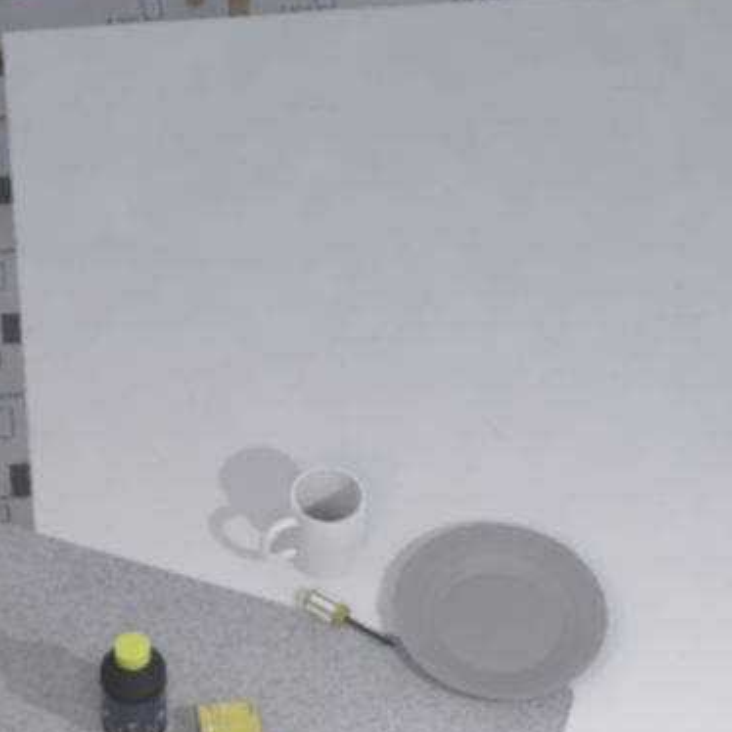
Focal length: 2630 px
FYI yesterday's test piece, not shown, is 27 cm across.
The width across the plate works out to 19 cm.
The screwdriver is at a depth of 243 cm.
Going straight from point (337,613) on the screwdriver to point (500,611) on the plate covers 15 cm.
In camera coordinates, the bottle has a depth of 230 cm.
